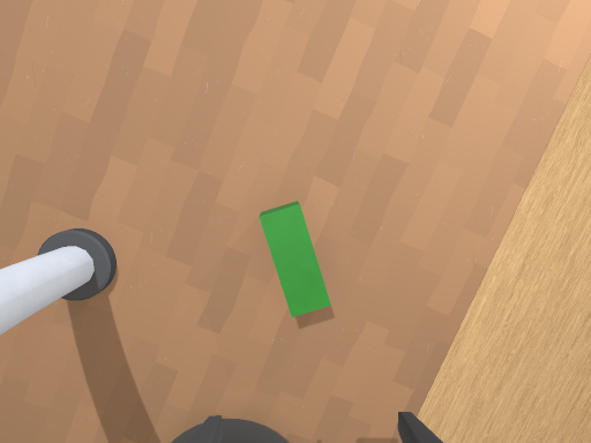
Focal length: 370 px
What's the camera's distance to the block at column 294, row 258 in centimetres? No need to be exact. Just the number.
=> 43
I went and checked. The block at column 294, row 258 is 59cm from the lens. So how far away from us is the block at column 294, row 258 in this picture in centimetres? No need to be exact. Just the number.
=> 59
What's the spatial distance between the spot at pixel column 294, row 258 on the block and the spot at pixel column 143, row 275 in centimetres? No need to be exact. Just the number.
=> 28
